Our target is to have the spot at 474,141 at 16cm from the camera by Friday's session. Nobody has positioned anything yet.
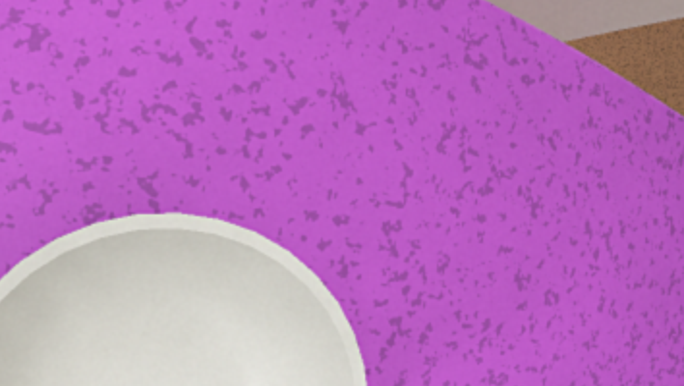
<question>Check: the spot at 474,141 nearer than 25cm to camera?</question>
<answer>yes</answer>
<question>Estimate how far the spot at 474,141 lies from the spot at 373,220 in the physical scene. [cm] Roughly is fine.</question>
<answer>roughly 4cm</answer>
